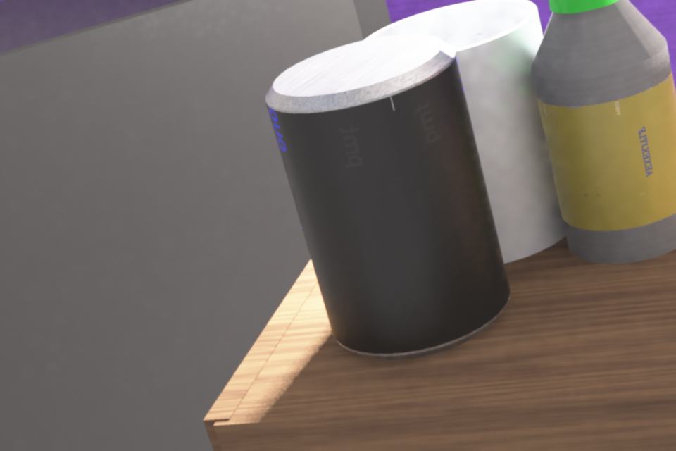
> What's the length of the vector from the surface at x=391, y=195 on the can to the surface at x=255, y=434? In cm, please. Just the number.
10
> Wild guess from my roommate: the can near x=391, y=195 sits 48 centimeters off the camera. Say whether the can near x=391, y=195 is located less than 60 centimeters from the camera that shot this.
Yes.
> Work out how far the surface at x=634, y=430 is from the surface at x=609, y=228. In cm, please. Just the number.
11
